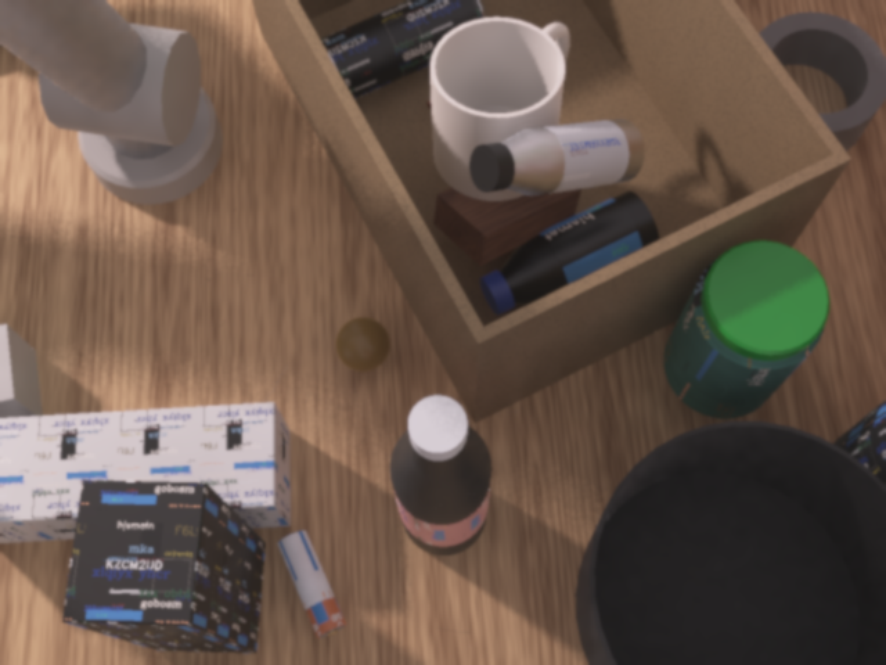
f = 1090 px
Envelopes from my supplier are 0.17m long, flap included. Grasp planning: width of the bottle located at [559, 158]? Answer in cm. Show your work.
Distance from the camera ≈ 70.1 cm
Endpoints: (552, 126), (561, 190)
Size in the image = √((561 - 552)² + (190 - 126)²) = 65 px
True size = distance from the camera × size in the image / focal length = 70.1 × 65 / 1090 = 4.2 cm
